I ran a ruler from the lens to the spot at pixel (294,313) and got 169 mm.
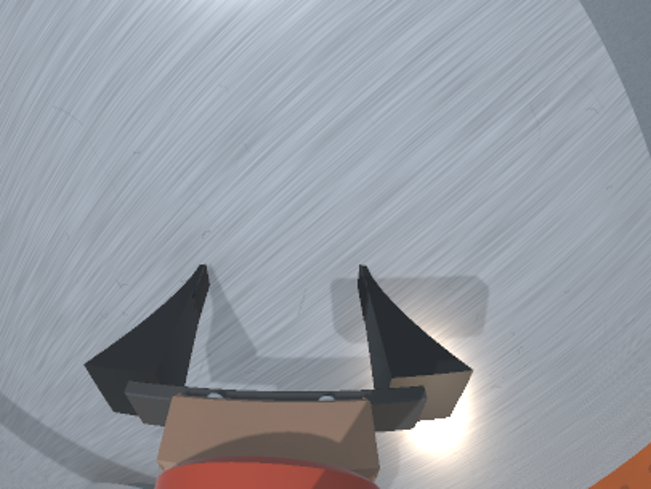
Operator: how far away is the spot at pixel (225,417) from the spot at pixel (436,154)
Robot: 118 mm
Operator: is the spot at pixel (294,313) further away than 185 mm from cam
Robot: no
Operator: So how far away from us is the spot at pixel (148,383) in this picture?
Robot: 96 mm
